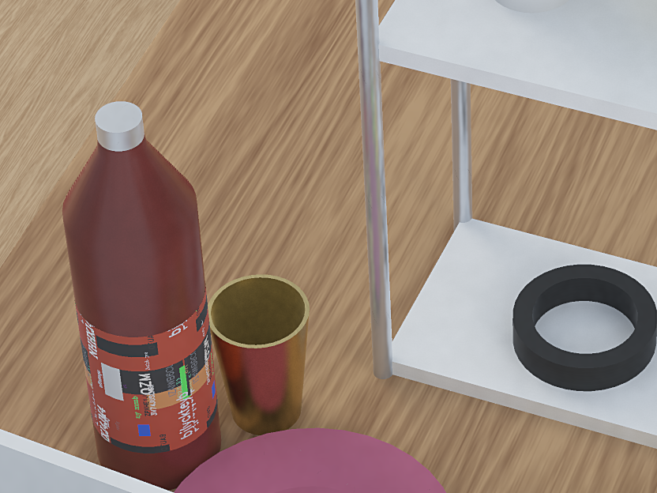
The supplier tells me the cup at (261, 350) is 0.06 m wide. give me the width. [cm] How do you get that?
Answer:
Actual span ~ 6.0 cm (given)
Answer: 6.0 cm
